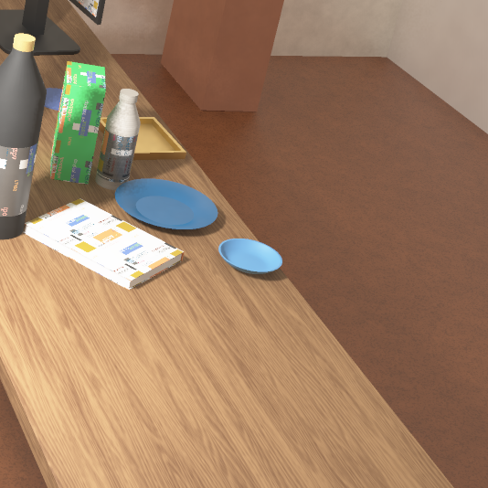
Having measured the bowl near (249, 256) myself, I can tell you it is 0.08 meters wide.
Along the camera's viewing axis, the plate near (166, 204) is 1.91 meters out.
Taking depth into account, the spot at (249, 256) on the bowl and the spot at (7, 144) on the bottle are 0.36 meters apart.
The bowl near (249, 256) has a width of 0.08 meters.
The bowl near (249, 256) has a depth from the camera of 1.82 meters.
